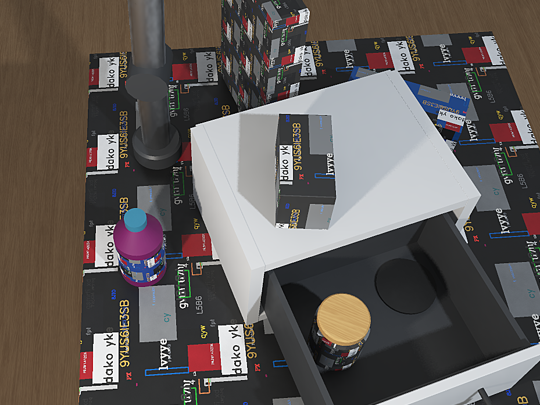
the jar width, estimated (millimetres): 68
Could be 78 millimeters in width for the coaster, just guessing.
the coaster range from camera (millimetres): 1037
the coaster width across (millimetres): 84
